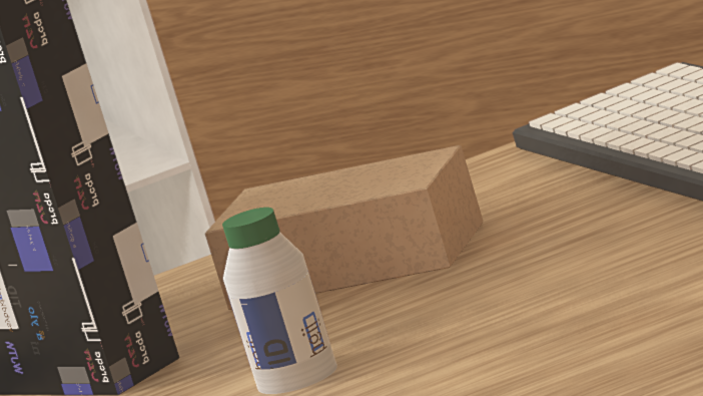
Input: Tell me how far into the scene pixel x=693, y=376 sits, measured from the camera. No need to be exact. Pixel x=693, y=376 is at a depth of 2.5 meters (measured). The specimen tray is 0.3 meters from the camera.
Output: 2.5 meters, going by the figure you gave.
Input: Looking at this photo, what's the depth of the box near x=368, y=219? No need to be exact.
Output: 2.9 meters from the camera.
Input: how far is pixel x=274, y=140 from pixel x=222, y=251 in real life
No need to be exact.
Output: It comes to 3.6 meters.
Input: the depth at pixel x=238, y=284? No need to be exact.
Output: It's 2.7 meters away.
